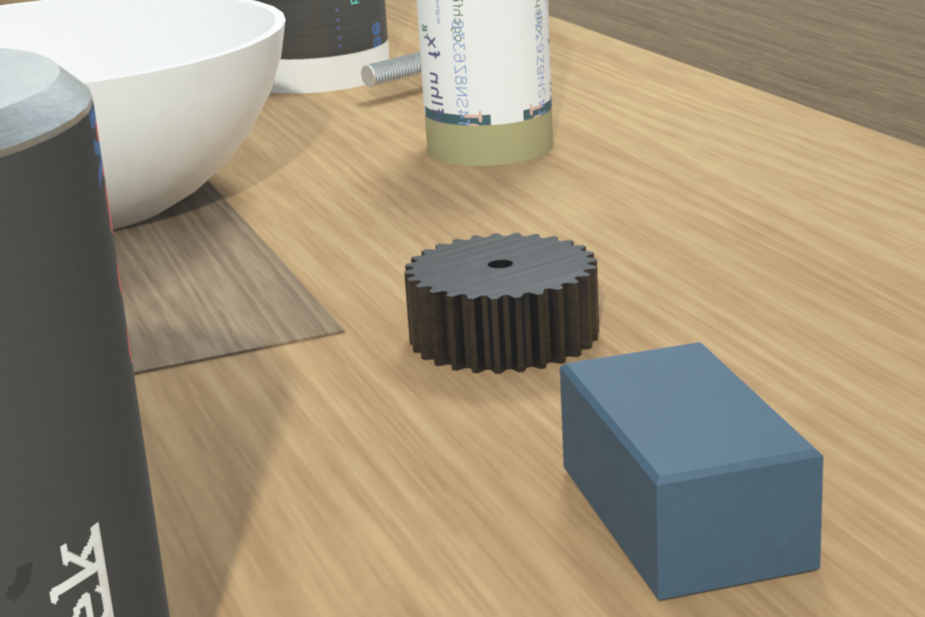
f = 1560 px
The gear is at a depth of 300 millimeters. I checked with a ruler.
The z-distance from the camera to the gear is 300 millimeters.
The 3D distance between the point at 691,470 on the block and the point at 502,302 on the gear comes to 88 millimeters.
